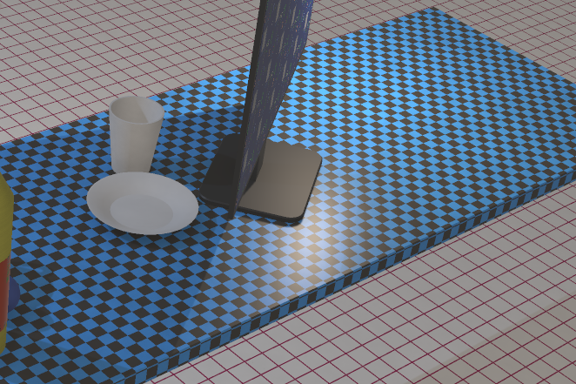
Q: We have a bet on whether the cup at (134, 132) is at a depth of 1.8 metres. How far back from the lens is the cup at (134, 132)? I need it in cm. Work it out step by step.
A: Physical span ≈ 7.5 cm
Endpoints: (110, 134), (158, 133)
Span in the image = √((158 − 110)² + (134 − 133)²) = 48 px
Focal length ≈ 1500 px
Distance from the camera = focal length × physical span ÷ span in the image = 1500 × 7.5 ÷ 48 = 234.4 cm
